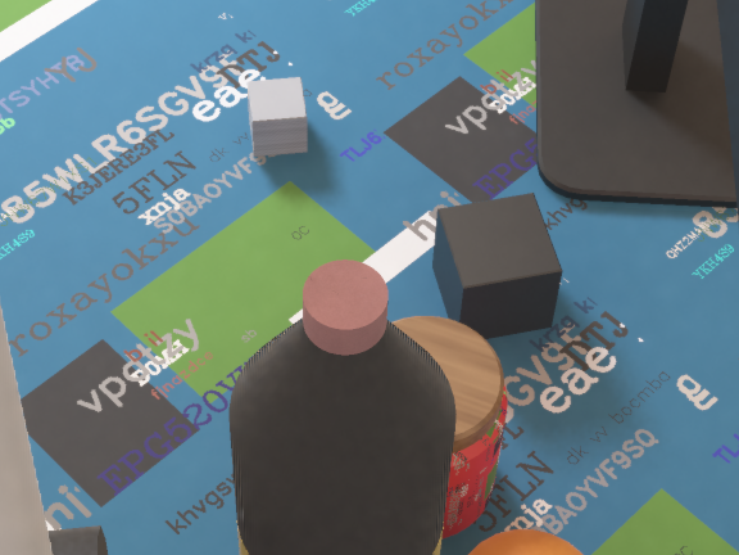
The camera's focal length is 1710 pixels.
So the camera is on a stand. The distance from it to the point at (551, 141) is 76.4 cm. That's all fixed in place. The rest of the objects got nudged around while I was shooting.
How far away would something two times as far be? 152.8 cm
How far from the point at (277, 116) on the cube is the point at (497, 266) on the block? 13 cm
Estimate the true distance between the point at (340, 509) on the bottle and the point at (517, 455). 22 cm
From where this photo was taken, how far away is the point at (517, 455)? 67.8 cm
